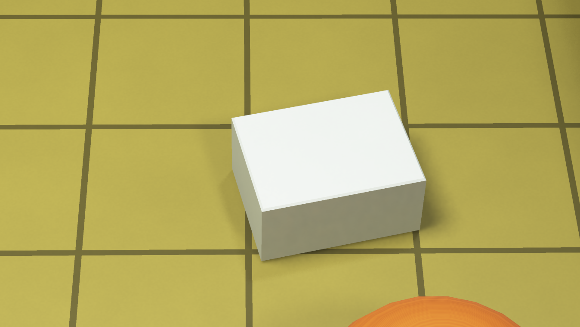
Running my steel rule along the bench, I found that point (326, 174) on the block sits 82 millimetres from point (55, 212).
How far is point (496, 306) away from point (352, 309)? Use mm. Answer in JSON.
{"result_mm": 41}
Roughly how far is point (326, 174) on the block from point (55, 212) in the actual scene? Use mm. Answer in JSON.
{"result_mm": 82}
